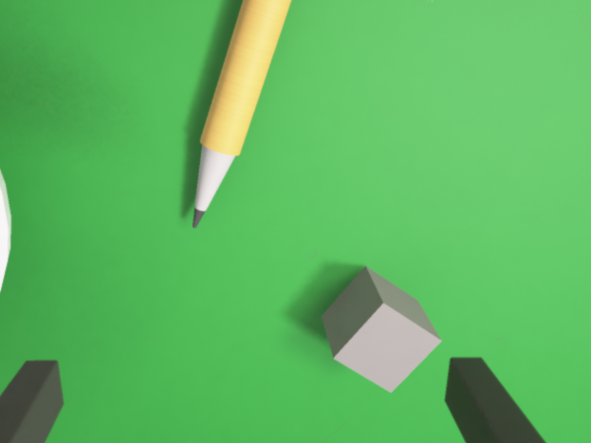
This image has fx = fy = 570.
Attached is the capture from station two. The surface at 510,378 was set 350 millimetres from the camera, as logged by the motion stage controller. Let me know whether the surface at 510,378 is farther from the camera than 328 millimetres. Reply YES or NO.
YES.
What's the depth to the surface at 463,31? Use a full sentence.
The distance between the lens and the surface at 463,31 is 266 millimetres.
